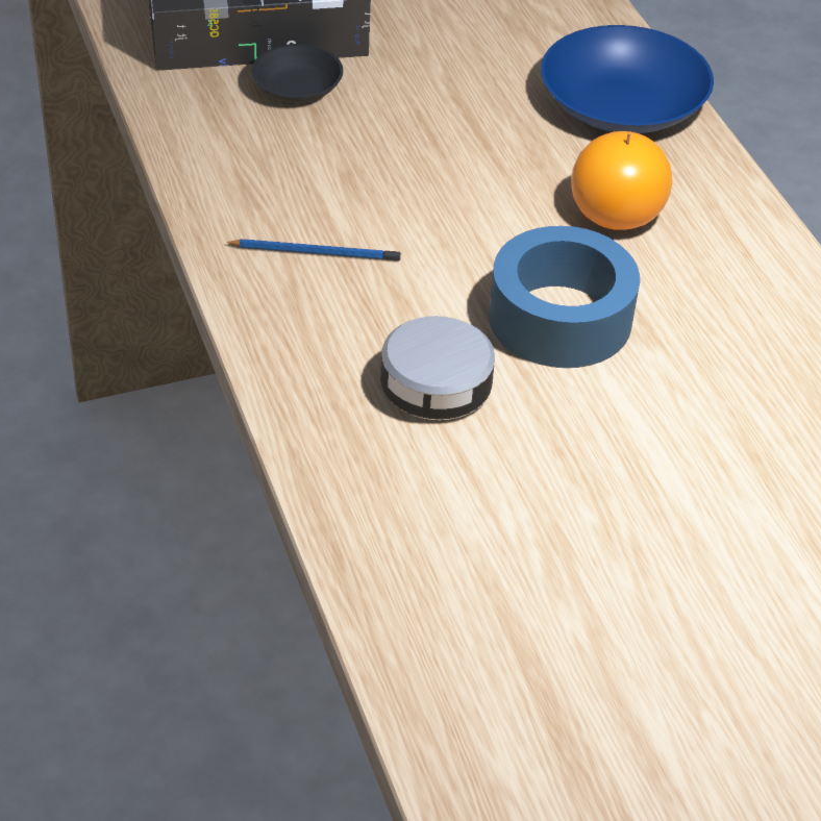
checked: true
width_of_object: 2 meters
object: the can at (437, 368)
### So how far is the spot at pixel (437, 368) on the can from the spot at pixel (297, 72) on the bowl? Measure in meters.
0.43 meters.

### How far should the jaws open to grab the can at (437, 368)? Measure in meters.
Roughly 0.08 meters. The 2 meters figure must have the wrong number or unit.

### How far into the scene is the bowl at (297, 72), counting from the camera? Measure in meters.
1.67 meters.

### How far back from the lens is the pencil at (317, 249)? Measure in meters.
1.49 meters.

